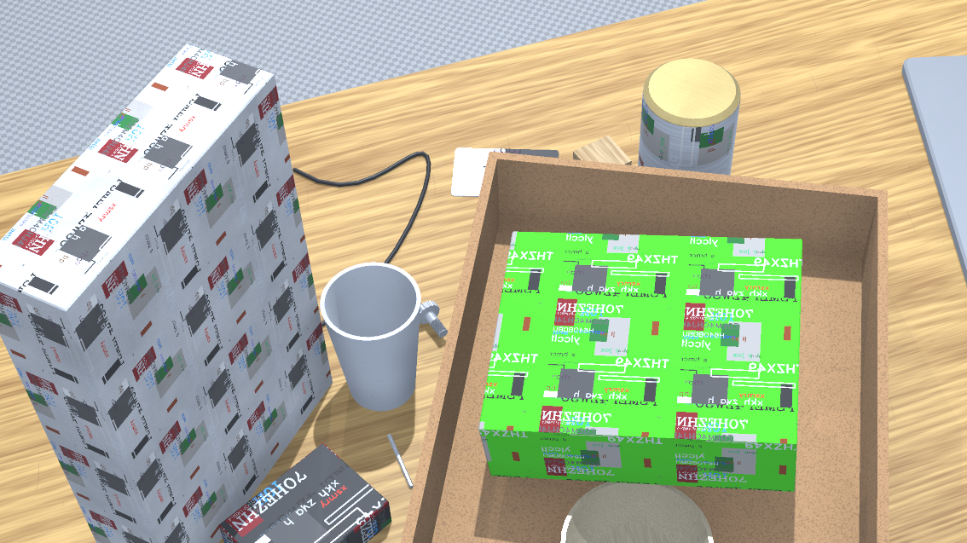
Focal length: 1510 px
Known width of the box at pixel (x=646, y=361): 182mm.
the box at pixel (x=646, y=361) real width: 182mm
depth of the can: 999mm
